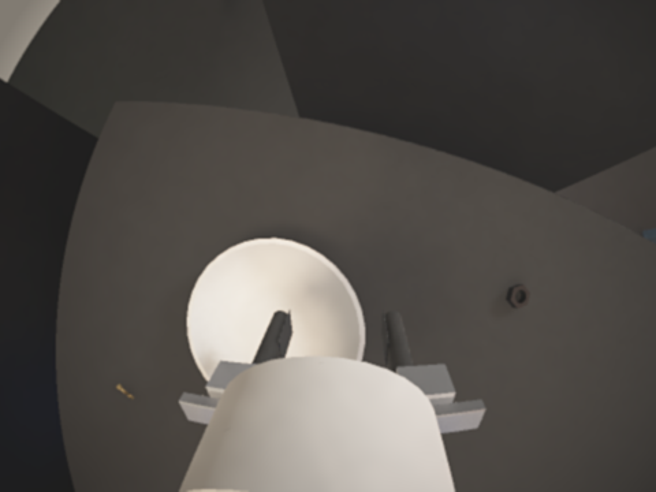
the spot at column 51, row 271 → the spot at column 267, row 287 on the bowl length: 53.8 centimetres
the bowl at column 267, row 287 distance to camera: 20.2 centimetres
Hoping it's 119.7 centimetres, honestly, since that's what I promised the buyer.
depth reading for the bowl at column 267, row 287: 20.2 centimetres
